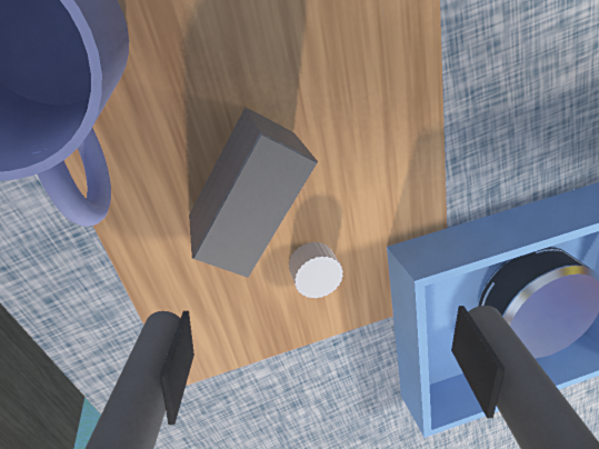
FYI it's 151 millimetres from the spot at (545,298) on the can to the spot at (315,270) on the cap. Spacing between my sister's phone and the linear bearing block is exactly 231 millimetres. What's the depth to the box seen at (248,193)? 186 millimetres
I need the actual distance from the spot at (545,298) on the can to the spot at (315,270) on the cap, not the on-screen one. 151 millimetres
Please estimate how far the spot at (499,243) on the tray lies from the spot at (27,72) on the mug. 252 millimetres
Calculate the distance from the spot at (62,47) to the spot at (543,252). 296 millimetres
